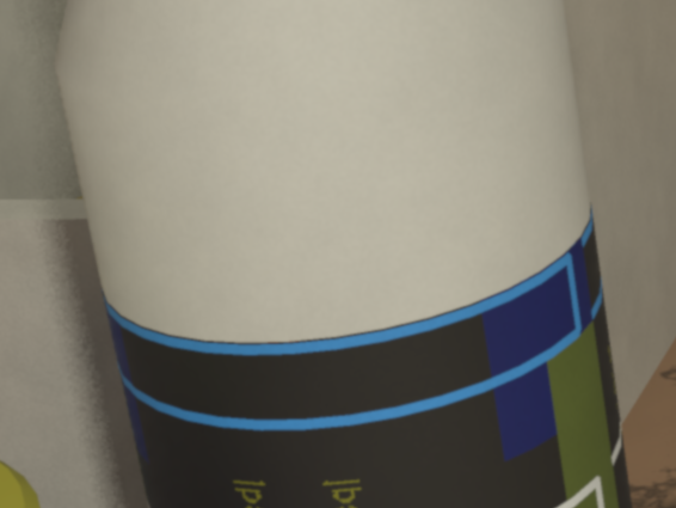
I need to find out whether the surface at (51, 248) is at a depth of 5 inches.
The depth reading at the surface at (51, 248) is 19 inches.
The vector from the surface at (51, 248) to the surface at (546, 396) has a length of 7 inches.
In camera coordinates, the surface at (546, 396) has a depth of 14 inches.
